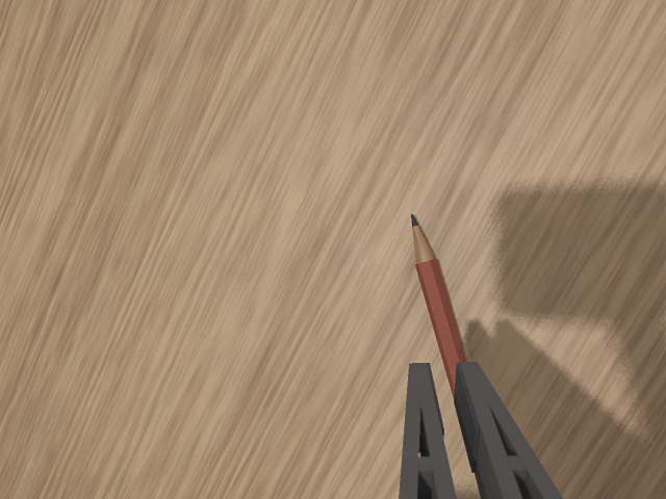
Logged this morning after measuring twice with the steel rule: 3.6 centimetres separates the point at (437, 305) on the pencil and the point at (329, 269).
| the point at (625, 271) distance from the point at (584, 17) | 6.9 centimetres |
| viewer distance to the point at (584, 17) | 13.4 centimetres |
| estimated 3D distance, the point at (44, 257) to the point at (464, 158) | 16.2 centimetres |
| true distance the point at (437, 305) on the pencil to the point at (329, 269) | 3.6 centimetres |
